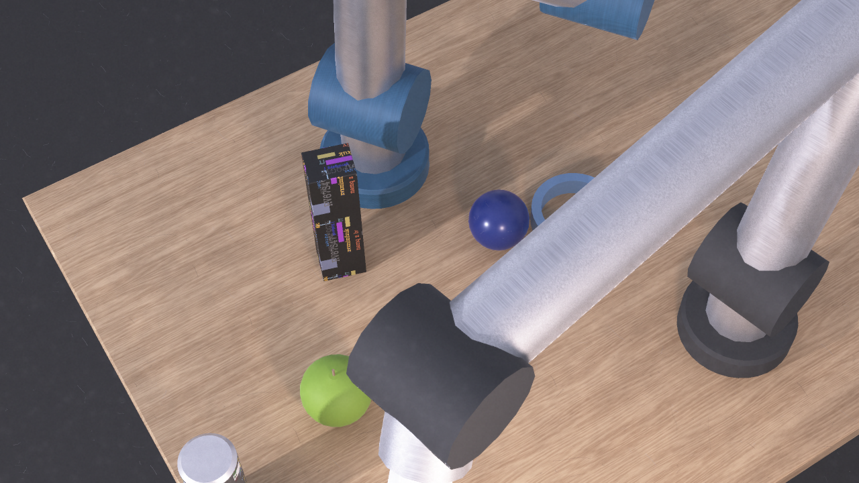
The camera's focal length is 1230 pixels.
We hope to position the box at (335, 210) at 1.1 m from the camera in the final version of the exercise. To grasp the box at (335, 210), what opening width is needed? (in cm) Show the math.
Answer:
Distance from the camera ≈ 124.4 cm
Opposite edges: (310, 215), (359, 208)
Size in pixels = √((359 − 310)² + (215 − 208)²) = 49 px
Actual size = distance from the camera × size in pixels ÷ focal length = 124.4 × 49 ÷ 1230 = 5.0 cm
